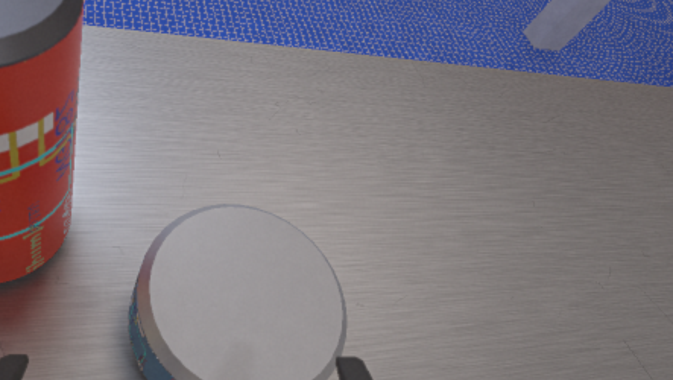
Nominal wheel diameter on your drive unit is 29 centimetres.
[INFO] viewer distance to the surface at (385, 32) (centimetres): 165
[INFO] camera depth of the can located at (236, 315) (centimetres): 18.4
